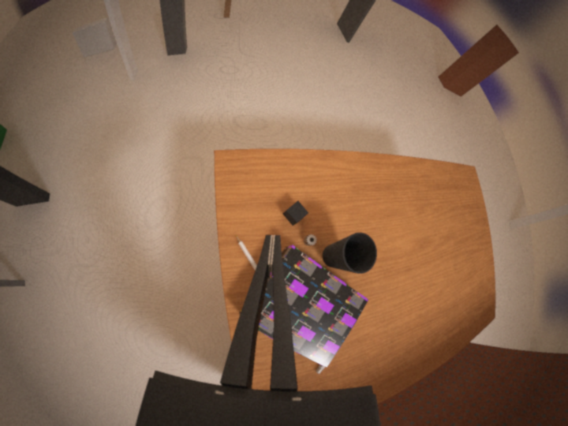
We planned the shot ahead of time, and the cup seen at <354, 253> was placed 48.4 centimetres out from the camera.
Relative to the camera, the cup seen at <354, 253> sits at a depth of 48.4 centimetres.
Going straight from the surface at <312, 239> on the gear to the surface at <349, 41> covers 236.2 centimetres.
